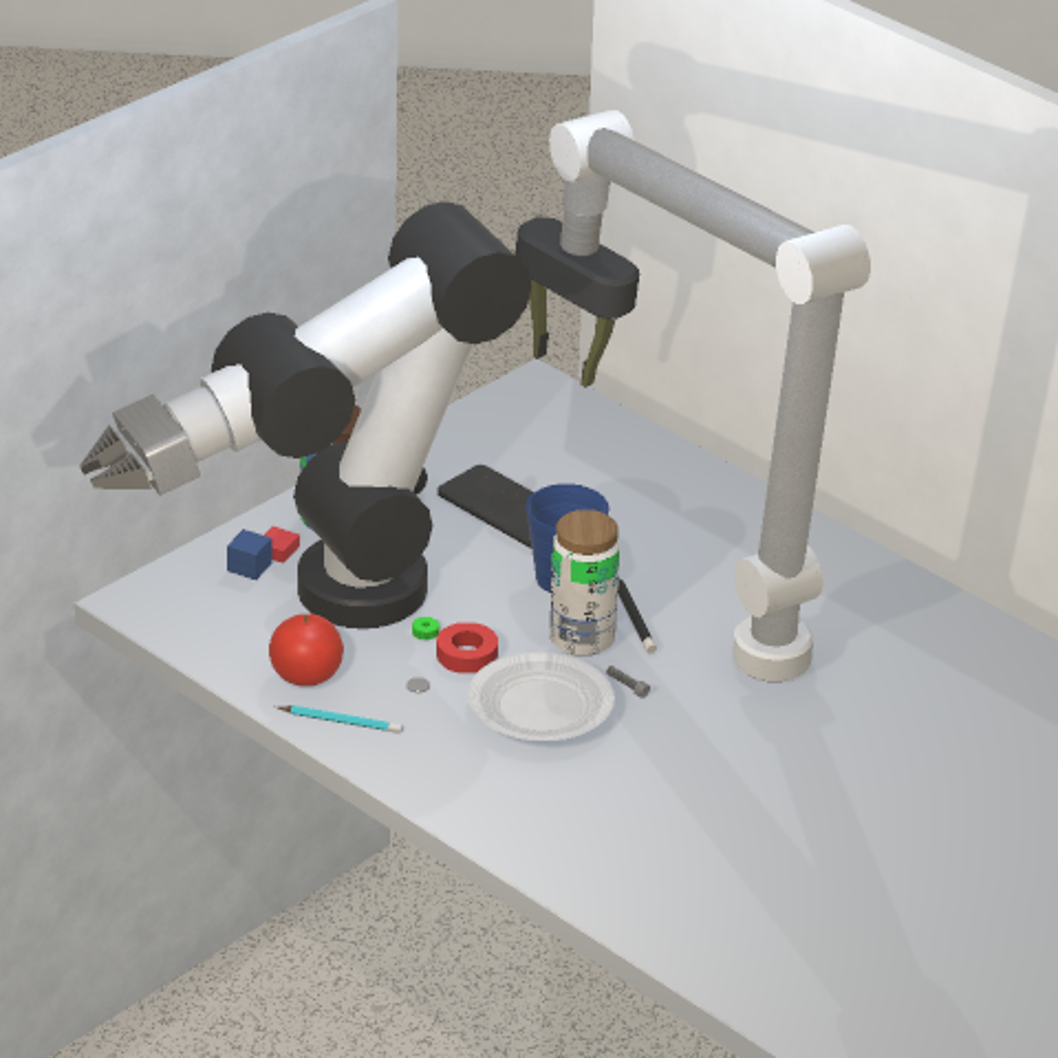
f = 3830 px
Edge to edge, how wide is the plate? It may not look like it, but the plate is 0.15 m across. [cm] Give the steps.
True size = 15.0 cm (your figure)
No estimate is needed, so the answer is 15.0 cm.
